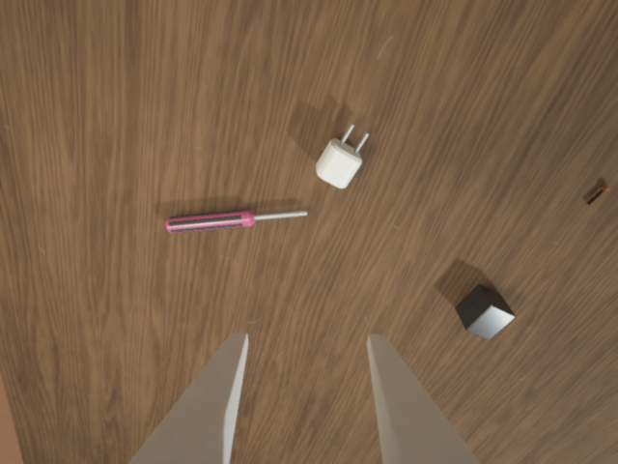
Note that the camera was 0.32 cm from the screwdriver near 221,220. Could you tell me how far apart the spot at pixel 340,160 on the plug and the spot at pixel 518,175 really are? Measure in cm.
15.2 cm
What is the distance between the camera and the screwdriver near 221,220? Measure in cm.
0.32 cm can't be right. It looks like about 29.8 cm.
